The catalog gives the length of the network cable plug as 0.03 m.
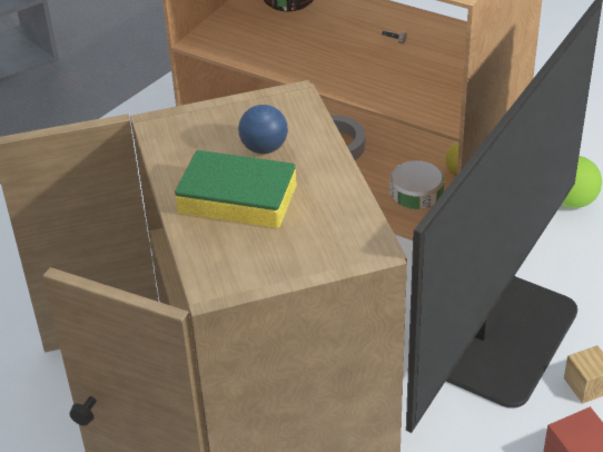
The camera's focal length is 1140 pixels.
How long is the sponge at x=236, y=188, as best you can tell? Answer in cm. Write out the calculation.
Distance ≈ 121.8 cm
Edge pixels: (181, 180), (291, 196)
Size in pixels = √((291 - 181)² + (196 - 180)²) = 111 px
Physical size = distance · size in pixels / focal length = 121.8 · 111 / 1140 = 11.9 cm
